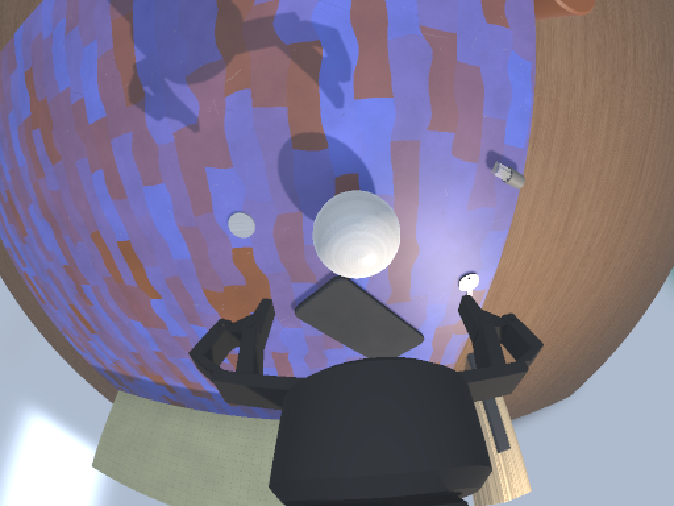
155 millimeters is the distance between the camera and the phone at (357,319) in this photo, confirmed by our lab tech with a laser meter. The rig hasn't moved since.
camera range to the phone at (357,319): 155 millimeters
